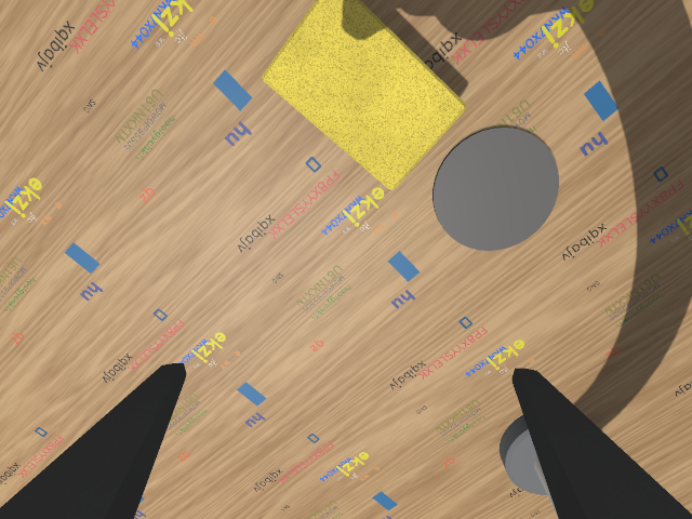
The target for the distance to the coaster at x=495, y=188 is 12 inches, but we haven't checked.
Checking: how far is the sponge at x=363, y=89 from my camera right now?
10.6 inches
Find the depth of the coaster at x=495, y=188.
12.8 inches
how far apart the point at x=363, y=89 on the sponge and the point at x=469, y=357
9.5 inches
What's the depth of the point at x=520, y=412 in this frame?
15.9 inches
